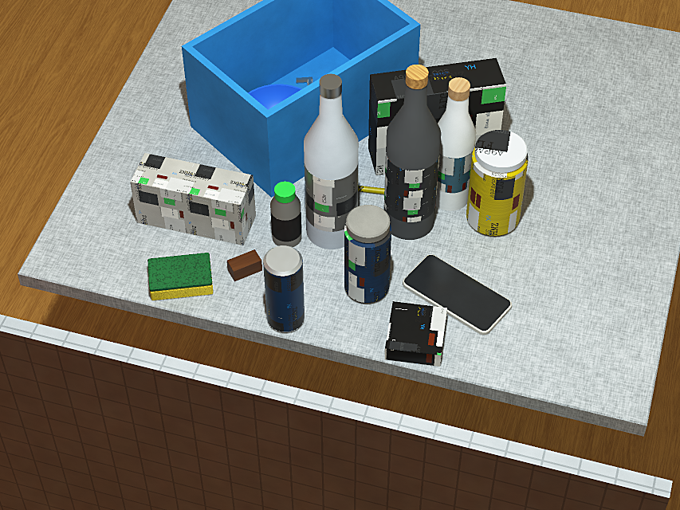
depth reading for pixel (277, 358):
289 cm
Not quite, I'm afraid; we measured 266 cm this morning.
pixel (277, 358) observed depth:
266 cm
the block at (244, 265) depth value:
187 cm
